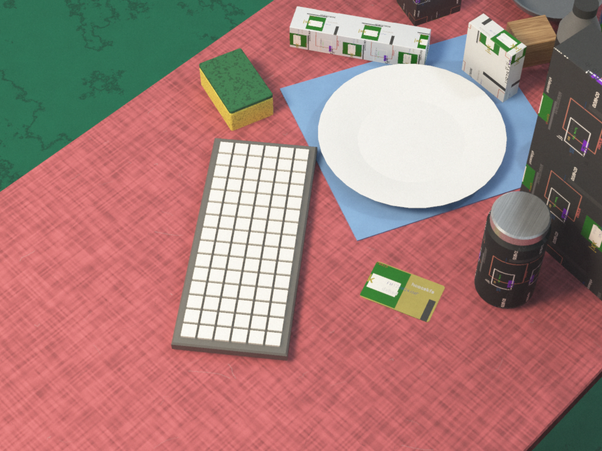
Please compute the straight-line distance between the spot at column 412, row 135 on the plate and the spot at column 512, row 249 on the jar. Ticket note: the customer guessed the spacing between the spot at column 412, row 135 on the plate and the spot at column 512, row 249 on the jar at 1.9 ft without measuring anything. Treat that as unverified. 1 ft
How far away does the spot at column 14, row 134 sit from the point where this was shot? 9 ft
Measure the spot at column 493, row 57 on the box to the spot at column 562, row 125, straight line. 0.9 ft
